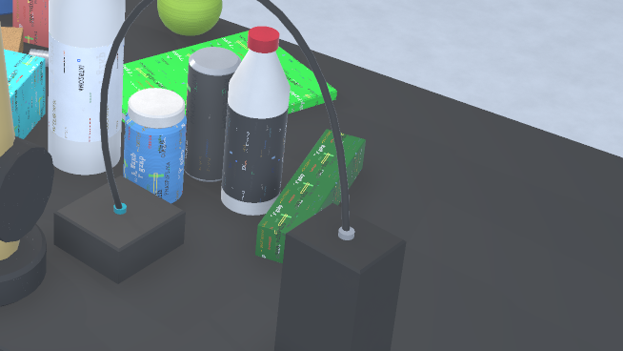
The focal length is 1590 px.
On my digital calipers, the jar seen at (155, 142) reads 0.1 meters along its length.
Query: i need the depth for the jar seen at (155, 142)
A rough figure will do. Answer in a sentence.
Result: It's 1.5 meters away.
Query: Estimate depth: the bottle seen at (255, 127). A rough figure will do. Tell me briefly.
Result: Depth: 1.5 meters.
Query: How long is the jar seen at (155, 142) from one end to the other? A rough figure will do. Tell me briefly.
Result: 0.1 meters end to end.
